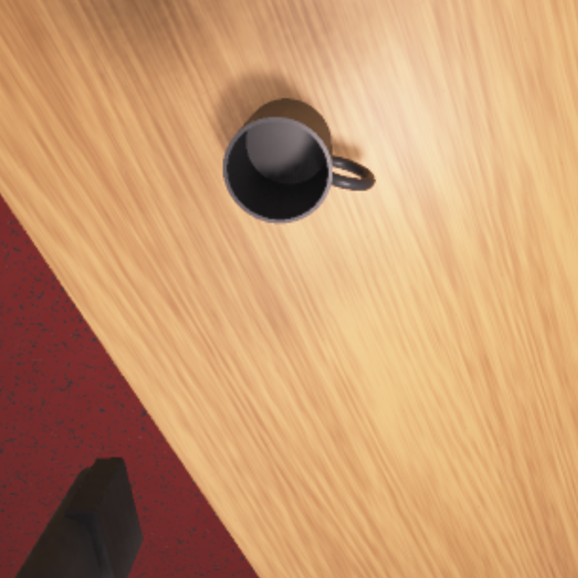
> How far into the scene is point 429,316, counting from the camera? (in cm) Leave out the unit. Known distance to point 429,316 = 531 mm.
53.1
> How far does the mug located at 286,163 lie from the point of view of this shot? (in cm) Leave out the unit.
46.6
